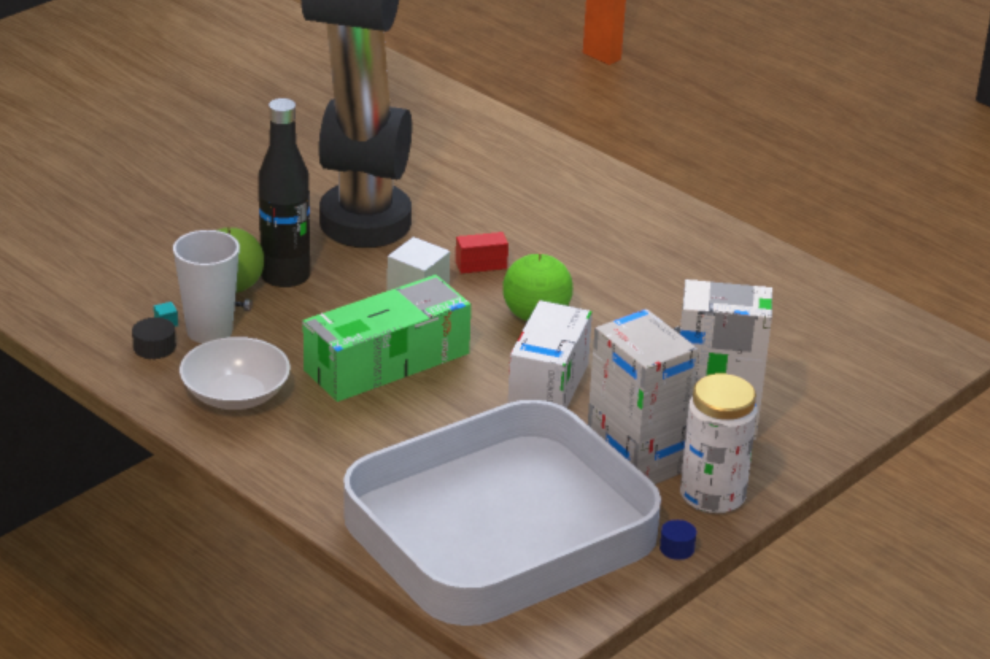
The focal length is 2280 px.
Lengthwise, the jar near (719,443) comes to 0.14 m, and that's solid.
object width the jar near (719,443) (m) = 0.06
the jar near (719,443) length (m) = 0.14
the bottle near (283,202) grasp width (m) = 0.05
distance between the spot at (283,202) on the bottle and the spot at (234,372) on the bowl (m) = 0.21
